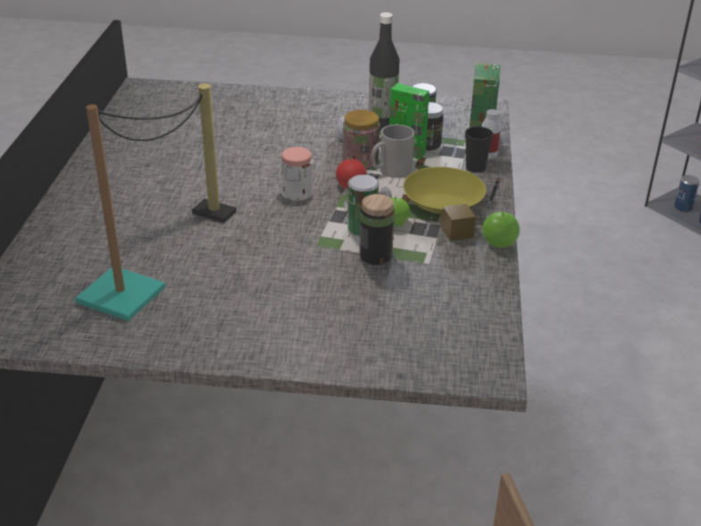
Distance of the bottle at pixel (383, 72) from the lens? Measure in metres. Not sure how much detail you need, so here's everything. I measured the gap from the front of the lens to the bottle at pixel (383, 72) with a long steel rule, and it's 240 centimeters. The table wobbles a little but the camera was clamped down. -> 2.4 m
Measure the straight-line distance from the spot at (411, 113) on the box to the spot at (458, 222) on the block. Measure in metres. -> 0.38 m
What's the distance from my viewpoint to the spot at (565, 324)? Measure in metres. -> 2.98 m
